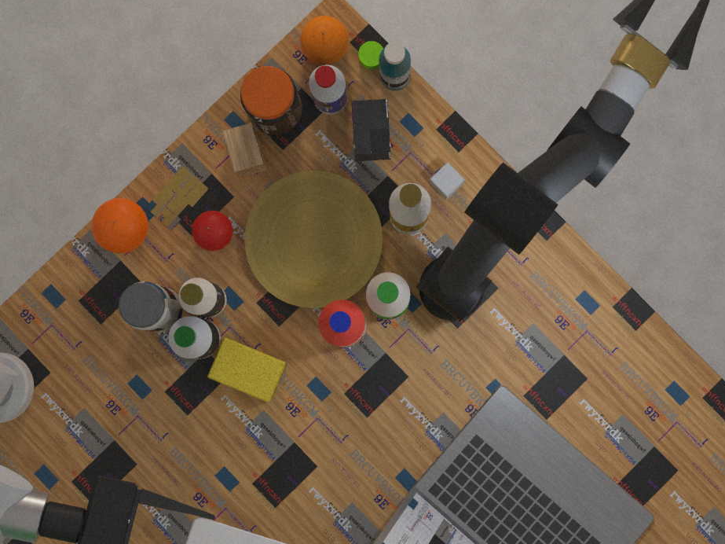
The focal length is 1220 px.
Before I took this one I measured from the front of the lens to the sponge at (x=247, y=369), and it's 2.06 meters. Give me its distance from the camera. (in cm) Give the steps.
Distance ≈ 206.0 cm (your figure)
Answer: 206.0 cm
